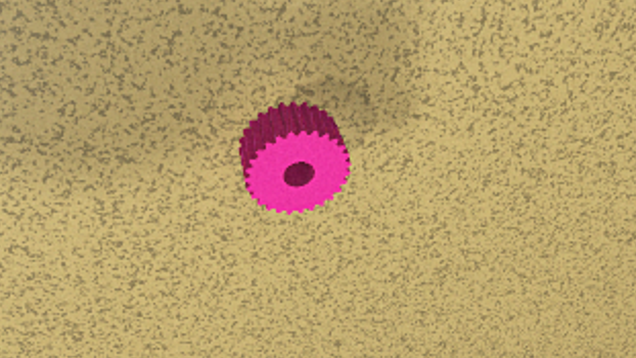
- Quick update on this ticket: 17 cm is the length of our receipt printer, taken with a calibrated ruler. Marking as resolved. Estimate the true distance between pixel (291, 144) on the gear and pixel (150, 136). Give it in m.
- 0.045 metres
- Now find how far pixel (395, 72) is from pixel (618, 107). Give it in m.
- 0.094 metres
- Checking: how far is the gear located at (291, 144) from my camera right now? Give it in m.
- 0.189 metres
